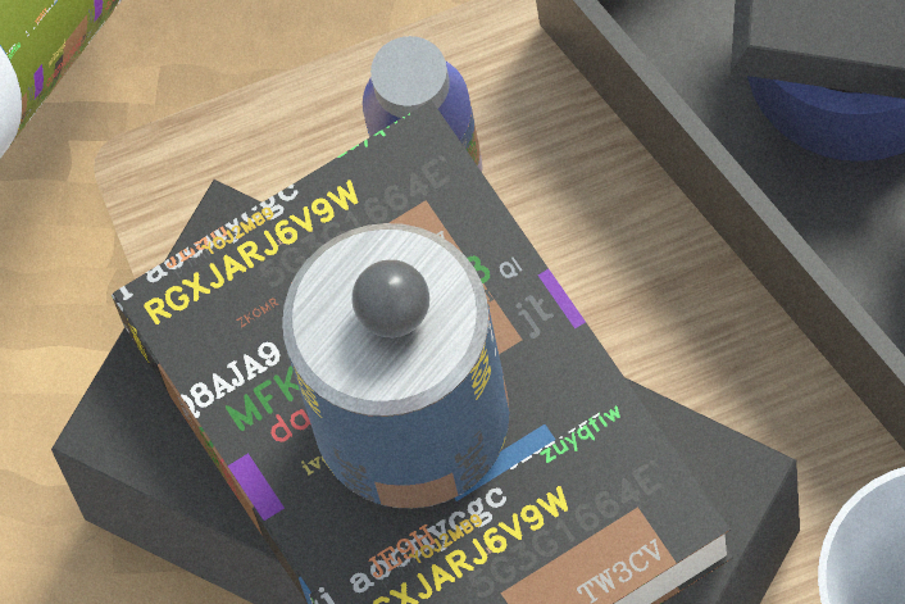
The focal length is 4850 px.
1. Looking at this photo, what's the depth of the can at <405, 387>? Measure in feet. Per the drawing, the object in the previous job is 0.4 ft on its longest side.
around 5.7 ft
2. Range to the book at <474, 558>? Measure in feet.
around 6 ft
